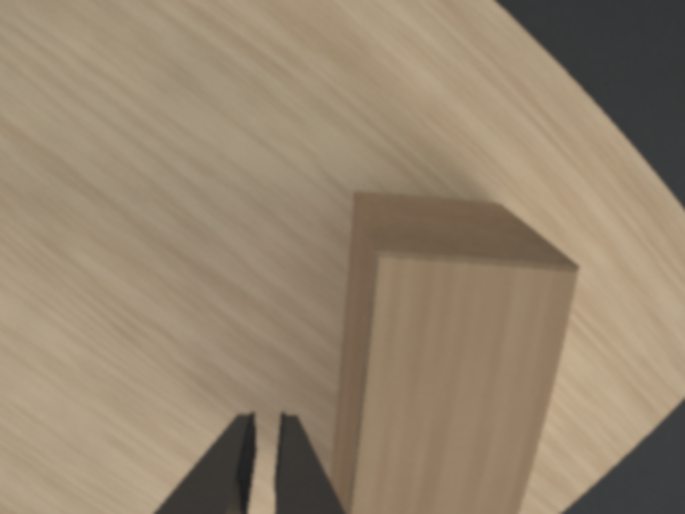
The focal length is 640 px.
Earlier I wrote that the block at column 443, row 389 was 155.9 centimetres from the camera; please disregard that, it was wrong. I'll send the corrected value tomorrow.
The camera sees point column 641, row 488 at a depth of 21.3 centimetres.
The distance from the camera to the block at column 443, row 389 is 12.6 centimetres.
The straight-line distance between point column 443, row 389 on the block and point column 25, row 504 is 16.8 centimetres.
